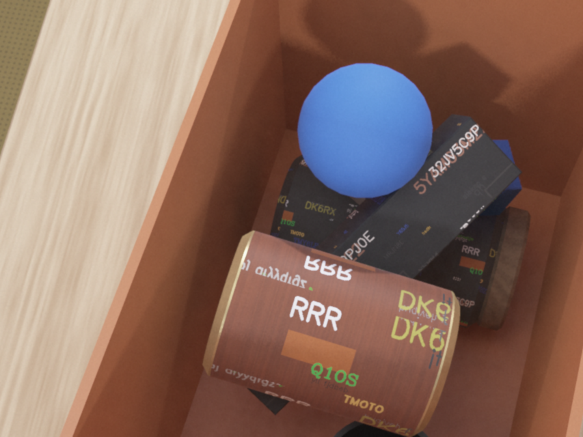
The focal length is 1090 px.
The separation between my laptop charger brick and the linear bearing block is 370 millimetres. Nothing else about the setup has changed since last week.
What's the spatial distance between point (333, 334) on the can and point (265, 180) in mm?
239 millimetres
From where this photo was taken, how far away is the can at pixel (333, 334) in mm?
495 millimetres
